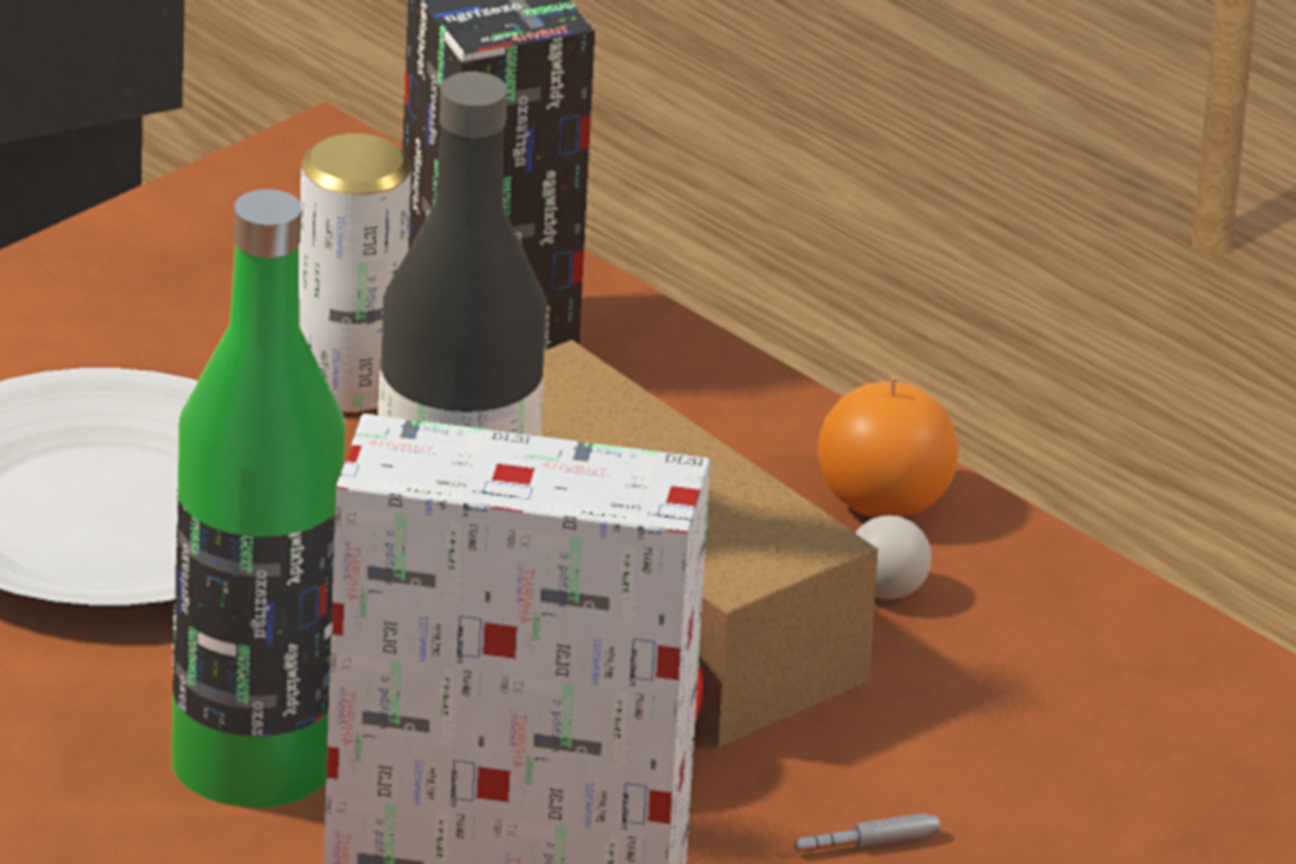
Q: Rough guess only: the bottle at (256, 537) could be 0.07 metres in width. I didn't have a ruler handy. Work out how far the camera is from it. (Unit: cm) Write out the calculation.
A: Actual span: about 7.1 cm
Endpoints: (178, 493), (335, 502)
Span in pixels = sqrt((335 - 178)^2 + (502 - 493)^2) = 157 px
Focal length: about 9250 px
Depth = focal length * actual span / span in pixels = 9250 * 7.1 / 157 = 418.3 cm
